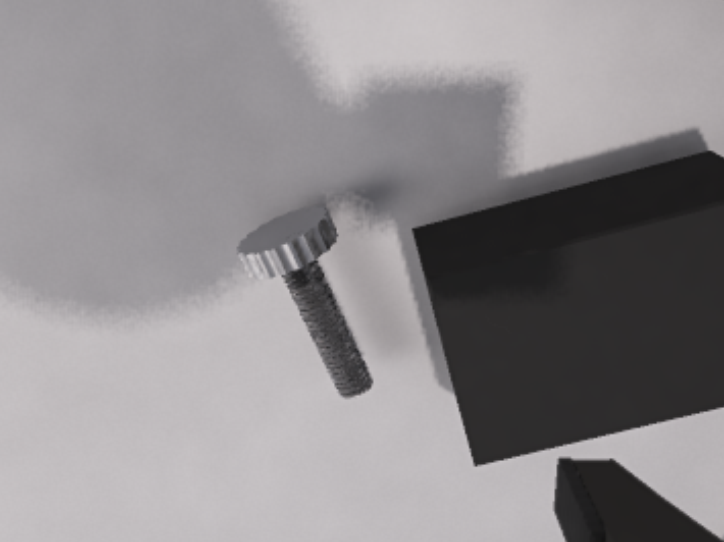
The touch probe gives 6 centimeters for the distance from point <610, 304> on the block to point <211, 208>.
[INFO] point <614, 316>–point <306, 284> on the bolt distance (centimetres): 4
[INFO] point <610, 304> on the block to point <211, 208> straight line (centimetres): 6
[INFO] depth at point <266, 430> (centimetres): 14
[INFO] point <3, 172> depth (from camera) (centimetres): 12
